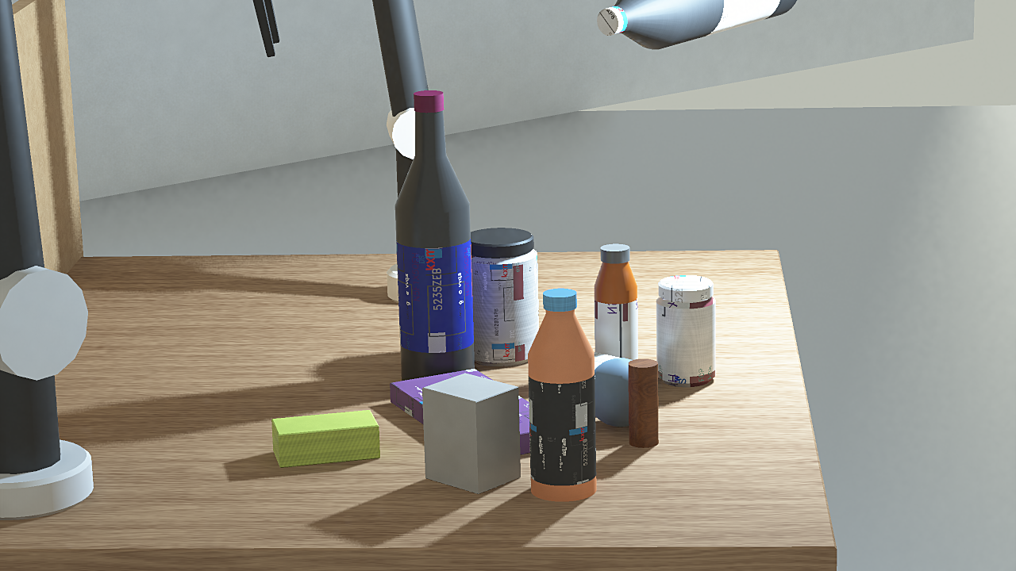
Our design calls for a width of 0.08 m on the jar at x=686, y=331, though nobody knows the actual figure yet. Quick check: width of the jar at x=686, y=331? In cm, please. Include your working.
Distance ≈ 251.0 cm
Edges: (656, 331), (715, 331)
Apparent size = 715 - 656 = 59 px
Focal length ≈ 2480 px
Actual size = distance · apparent size / focal length = 251.0 · 59 / 2480 = 6.0 cm
